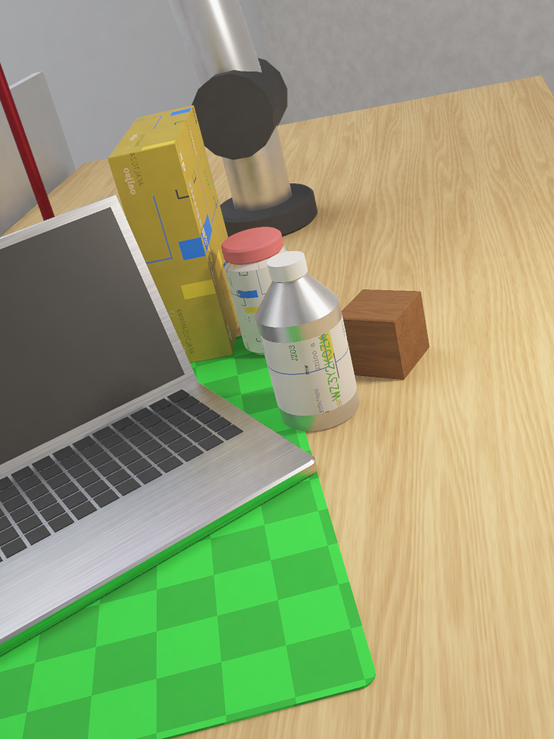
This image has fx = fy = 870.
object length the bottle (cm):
14.7
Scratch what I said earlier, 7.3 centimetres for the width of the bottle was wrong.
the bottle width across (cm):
6.7
